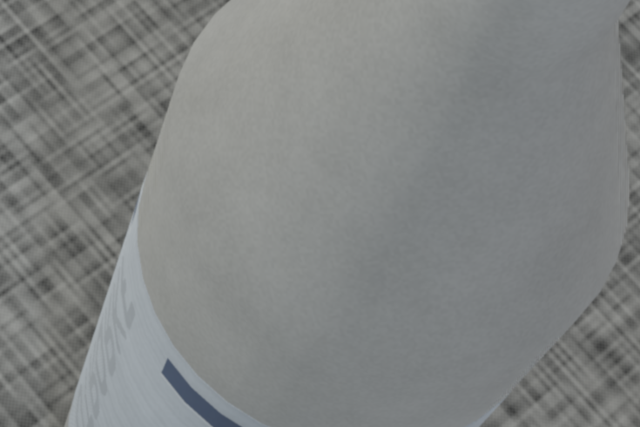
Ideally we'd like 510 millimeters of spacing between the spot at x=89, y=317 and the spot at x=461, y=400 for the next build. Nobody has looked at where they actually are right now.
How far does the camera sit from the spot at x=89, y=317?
473 millimeters
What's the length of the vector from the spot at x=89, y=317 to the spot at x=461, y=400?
194 millimeters
